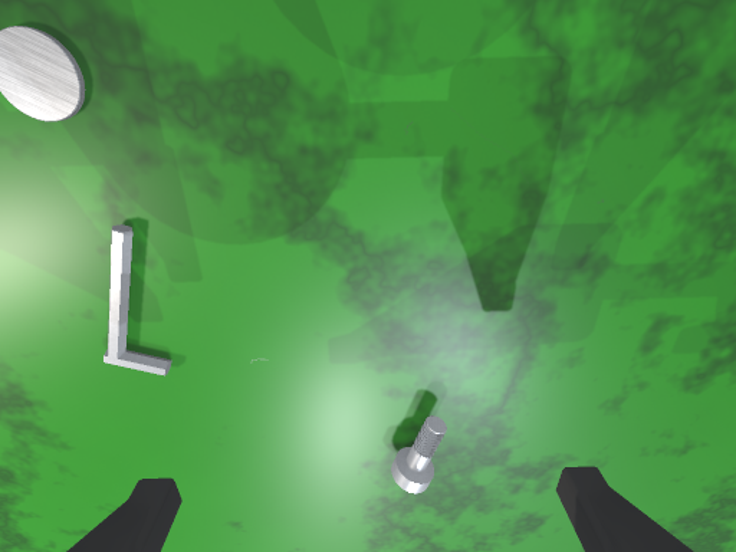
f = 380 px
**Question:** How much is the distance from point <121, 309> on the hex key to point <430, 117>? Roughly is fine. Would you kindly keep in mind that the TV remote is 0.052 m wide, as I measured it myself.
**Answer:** 0.1 m

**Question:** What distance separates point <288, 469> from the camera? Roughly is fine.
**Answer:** 0.15 m

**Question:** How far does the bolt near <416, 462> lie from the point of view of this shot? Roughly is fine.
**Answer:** 0.14 m

